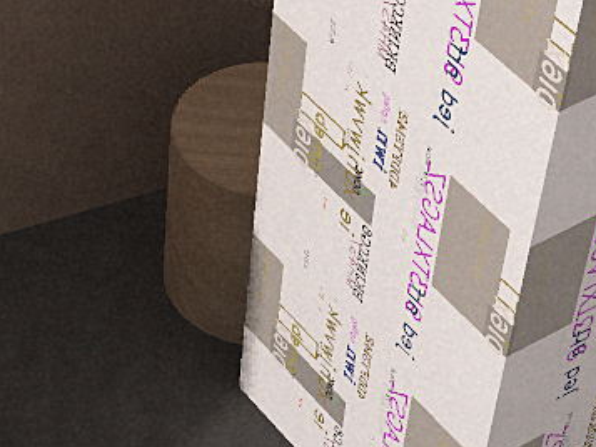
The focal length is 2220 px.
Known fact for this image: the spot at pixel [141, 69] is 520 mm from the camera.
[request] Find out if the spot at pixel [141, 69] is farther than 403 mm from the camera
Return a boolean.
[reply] True
